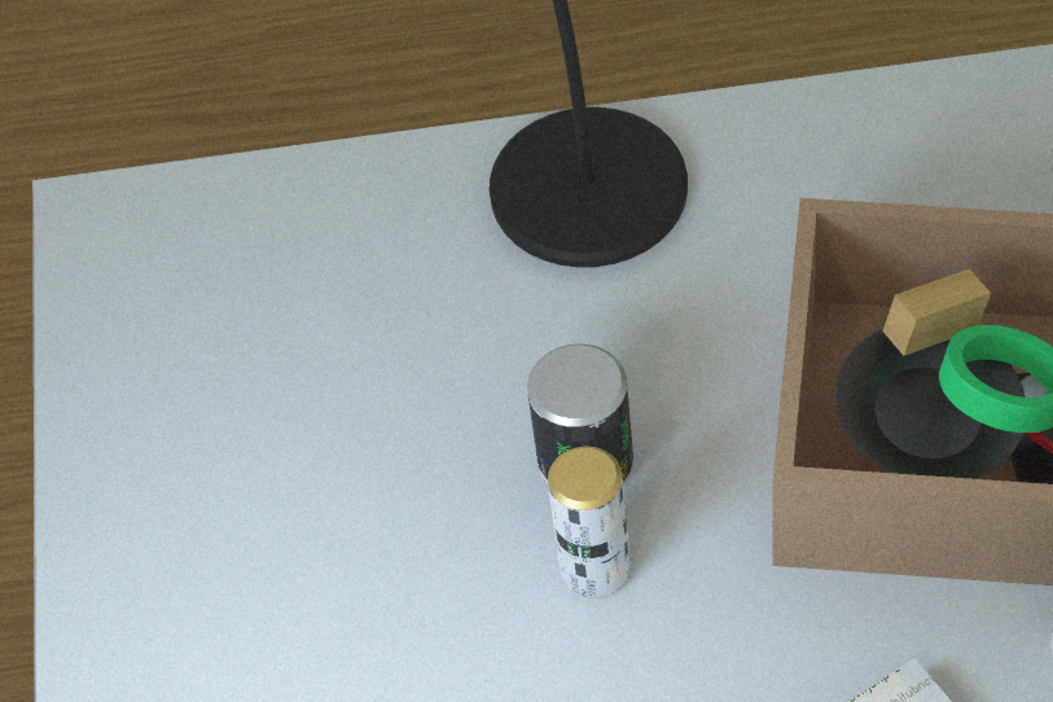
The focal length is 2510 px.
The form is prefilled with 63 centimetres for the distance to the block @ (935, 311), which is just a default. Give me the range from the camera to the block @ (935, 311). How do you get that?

Real span ≈ 8.6 cm
Opposite edges: (883, 331), (990, 292)
Apparent span = sqrt((990 - 883)^2 + (331 - 292)^2) = 114 px
Depth = focal length * real span / apparent span = 2510 * 8.6 / 114 = 189.4 cm
